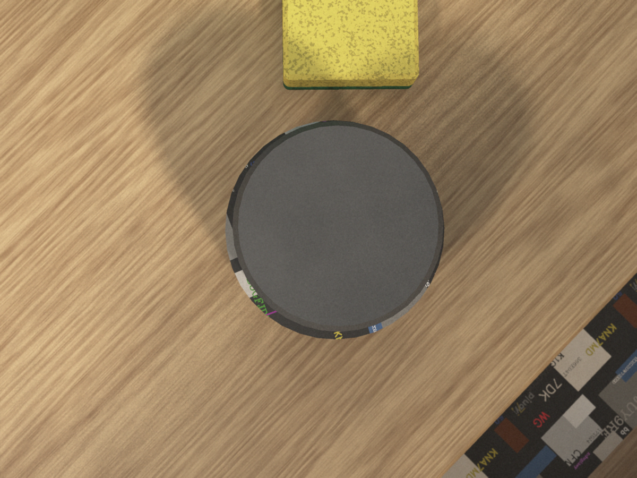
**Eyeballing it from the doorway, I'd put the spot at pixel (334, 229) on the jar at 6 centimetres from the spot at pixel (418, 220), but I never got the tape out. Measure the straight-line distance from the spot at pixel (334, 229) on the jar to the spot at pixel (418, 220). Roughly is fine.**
Roughly 3 centimetres.

